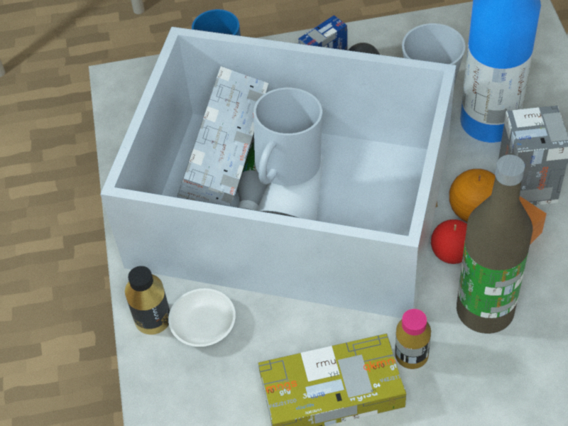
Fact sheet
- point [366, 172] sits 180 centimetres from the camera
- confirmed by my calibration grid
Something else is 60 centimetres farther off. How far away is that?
240 centimetres
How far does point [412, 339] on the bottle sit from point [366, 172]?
About 36.9 centimetres
